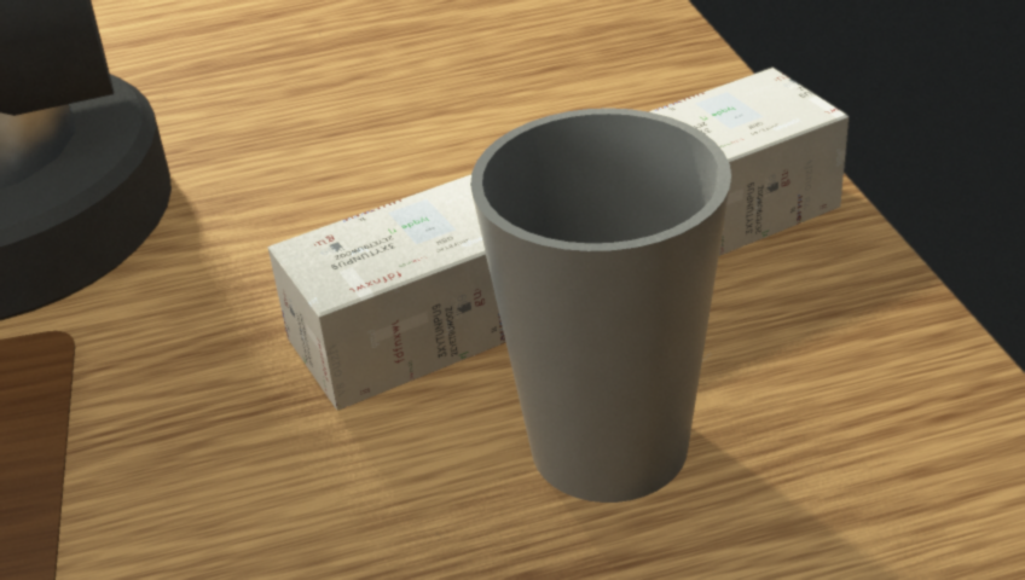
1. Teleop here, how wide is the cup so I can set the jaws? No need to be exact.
6 cm
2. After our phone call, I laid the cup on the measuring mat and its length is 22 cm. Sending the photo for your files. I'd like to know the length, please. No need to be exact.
22 cm
